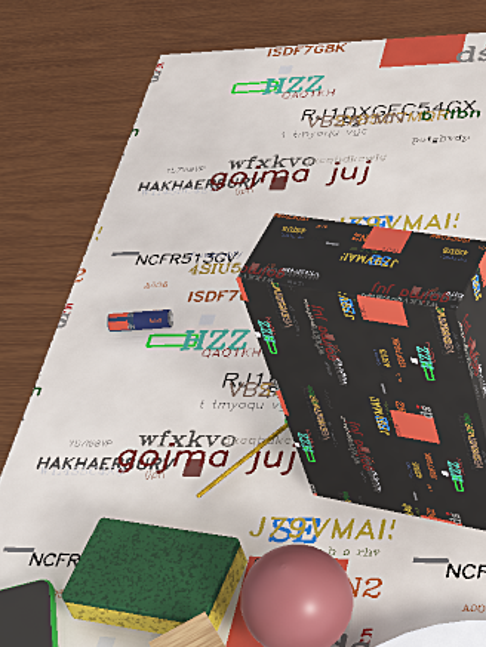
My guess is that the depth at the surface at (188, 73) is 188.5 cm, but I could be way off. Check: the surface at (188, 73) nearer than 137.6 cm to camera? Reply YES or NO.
NO
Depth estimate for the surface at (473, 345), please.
about 111.1 cm
